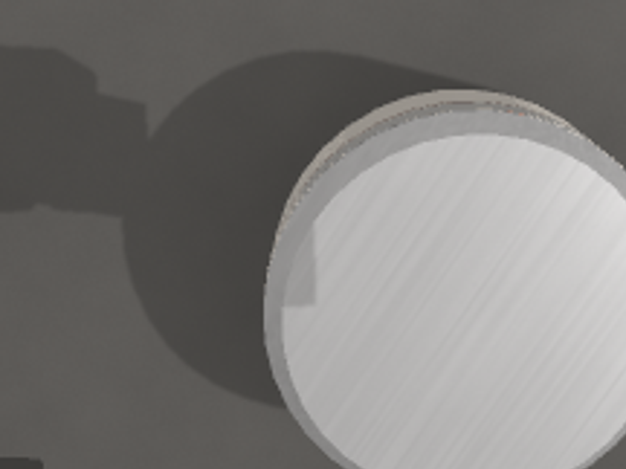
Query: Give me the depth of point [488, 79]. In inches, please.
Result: 8.2 inches
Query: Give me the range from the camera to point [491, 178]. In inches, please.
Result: 7 inches
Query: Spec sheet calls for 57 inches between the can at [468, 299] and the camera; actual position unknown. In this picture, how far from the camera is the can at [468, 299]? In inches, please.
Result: 7.4 inches
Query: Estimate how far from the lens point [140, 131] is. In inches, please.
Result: 8.4 inches
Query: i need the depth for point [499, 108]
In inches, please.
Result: 7.2 inches
